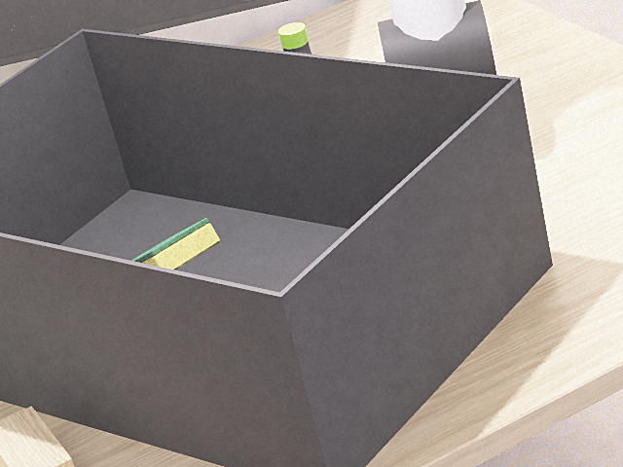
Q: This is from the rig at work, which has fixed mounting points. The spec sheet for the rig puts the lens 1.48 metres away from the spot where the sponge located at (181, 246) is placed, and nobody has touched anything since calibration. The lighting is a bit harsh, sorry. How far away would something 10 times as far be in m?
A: That comes to 14.8 metres.
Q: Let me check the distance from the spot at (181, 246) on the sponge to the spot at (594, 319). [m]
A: It comes to 0.34 metres.
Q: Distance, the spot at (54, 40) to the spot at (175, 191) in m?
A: 0.21 metres
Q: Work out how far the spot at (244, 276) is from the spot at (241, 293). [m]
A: It comes to 0.35 metres.
